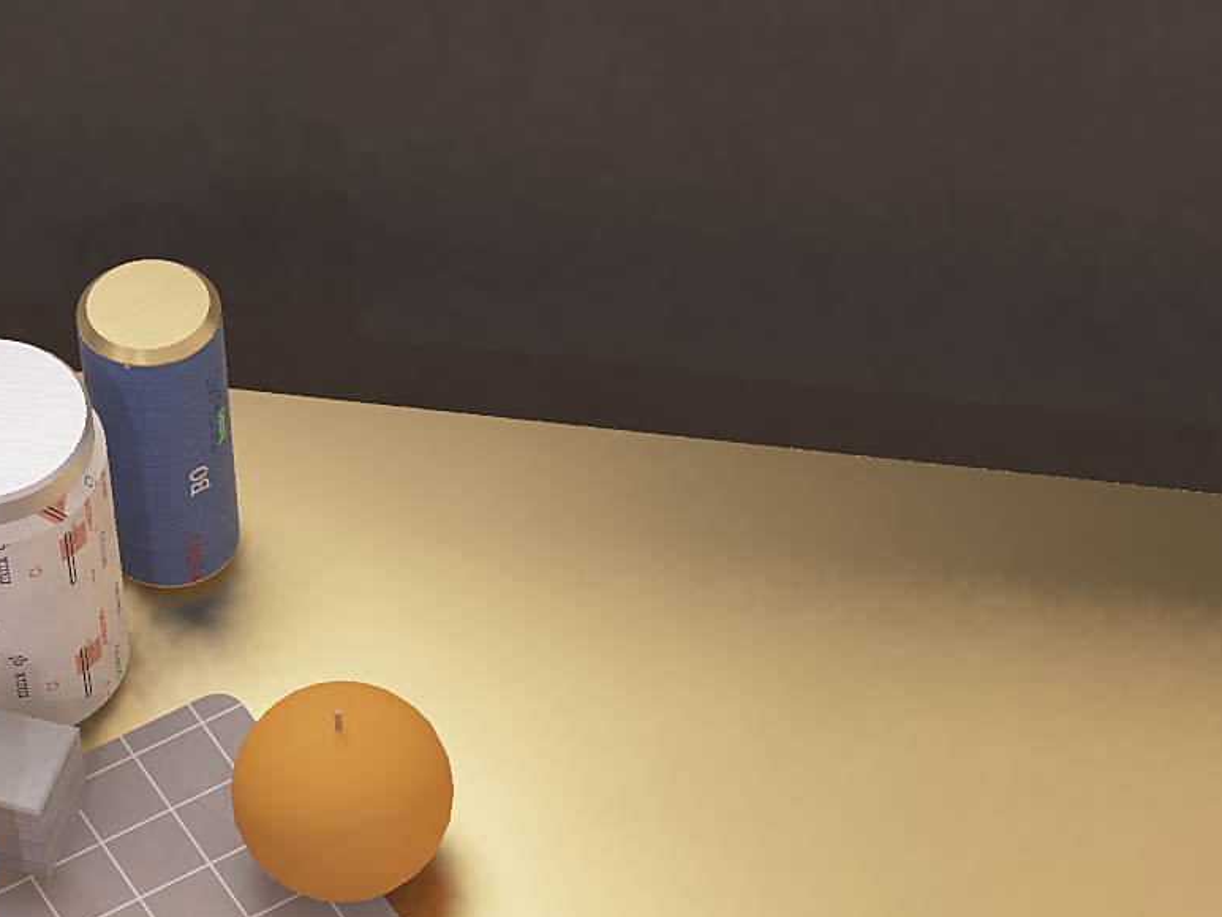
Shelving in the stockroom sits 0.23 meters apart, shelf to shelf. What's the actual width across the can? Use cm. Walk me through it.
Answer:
Depth ≈ 147.7 cm
Edge pixels: (103, 430), (230, 415)
Size in pixels = √((230 - 103)² + (430 - 415)²) = 128 px
Focal length ≈ 3990 px
Actual size = depth × size in pixels / focal length = 147.7 × 128 / 3990 = 4.7 cm
